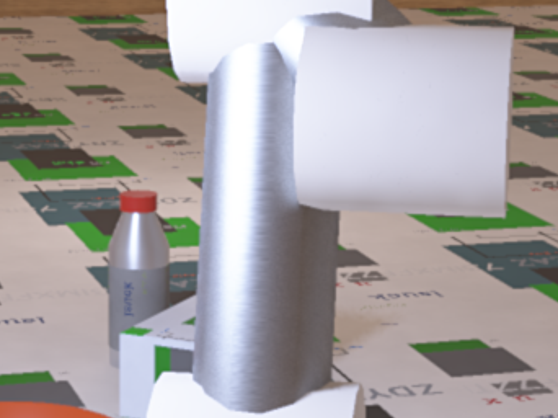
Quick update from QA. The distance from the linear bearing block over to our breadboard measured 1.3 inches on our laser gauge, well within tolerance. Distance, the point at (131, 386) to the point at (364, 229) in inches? About 27 inches
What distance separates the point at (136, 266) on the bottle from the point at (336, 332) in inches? About 8.8 inches
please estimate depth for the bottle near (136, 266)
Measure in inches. About 62.6 inches
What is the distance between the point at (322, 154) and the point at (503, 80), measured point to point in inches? About 4 inches
